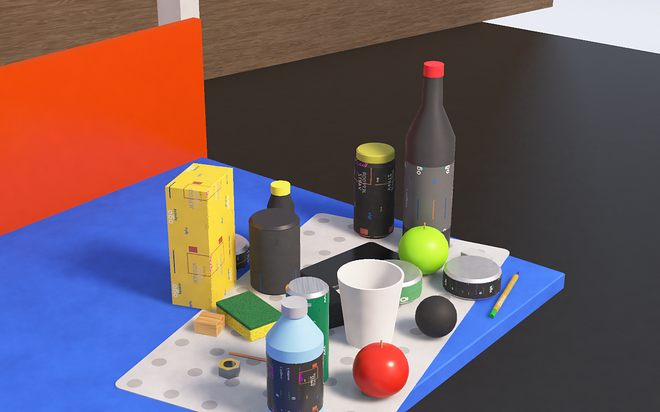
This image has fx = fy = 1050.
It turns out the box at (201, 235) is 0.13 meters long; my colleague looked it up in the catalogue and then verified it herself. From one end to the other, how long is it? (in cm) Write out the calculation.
Actual span = 13.0 cm (your figure)
No estimate is needed, so the answer is 13.0 cm.
